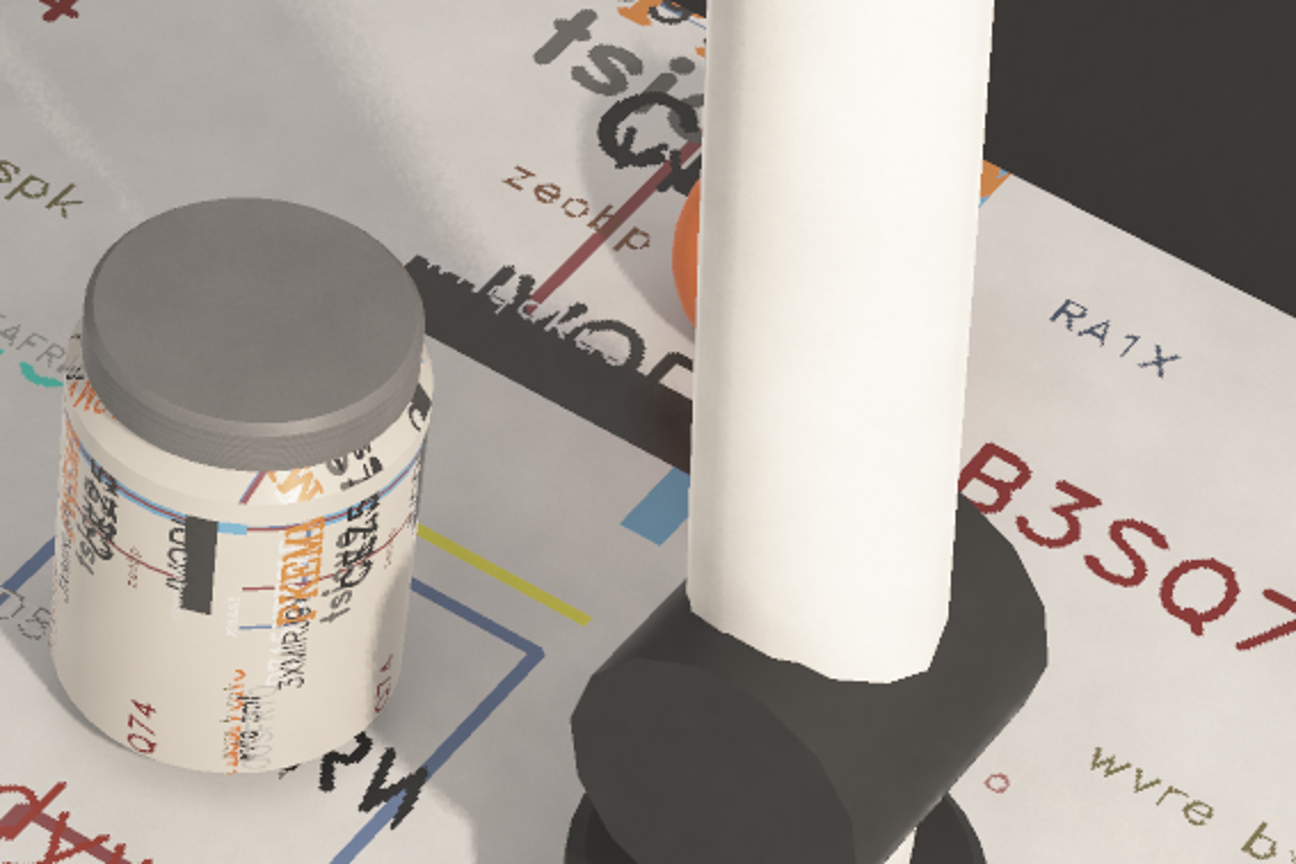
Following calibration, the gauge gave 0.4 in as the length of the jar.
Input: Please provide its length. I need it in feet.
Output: 0.4 in can't be right. It looks like about 0.4 feet.
